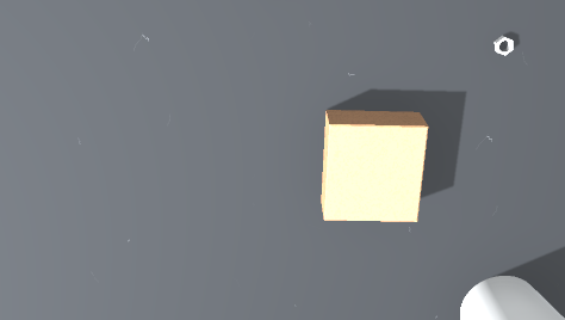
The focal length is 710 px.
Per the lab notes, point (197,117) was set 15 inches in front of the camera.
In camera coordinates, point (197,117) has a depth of 15 inches.
